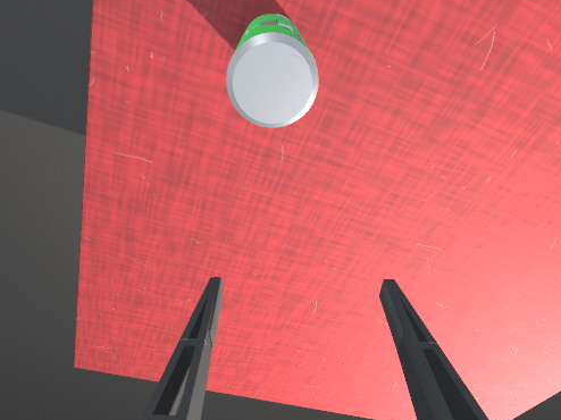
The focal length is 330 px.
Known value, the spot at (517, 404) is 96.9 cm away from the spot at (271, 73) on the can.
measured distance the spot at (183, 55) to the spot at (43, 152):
157.6 cm
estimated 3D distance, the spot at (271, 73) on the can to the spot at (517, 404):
96.9 cm
